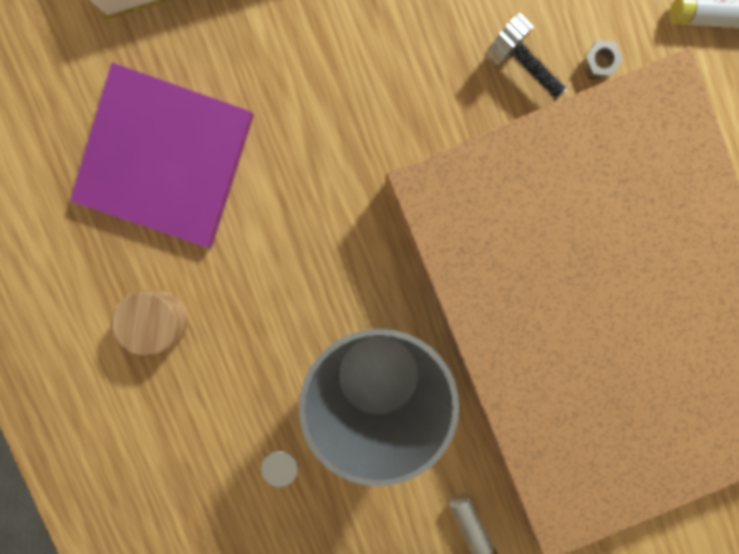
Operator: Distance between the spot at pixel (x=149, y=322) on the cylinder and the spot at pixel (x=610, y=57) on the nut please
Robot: Around 317 millimeters
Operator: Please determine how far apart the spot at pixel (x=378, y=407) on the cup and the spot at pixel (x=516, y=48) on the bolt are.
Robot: Around 229 millimeters
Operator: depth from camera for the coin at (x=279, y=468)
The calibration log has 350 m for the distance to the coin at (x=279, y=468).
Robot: I think there's been a mix-up: it looks like 346 millimeters, not 350 m.
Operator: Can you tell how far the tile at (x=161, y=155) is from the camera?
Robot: Around 332 millimeters
